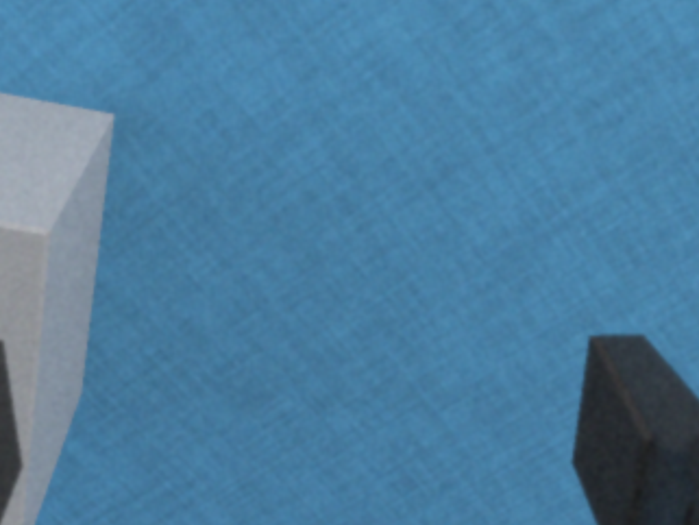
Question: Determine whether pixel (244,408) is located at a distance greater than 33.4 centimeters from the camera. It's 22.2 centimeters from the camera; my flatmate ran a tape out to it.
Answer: no

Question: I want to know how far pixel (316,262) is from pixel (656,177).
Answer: 6.9 centimeters

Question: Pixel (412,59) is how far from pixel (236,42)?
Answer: 3.3 centimeters

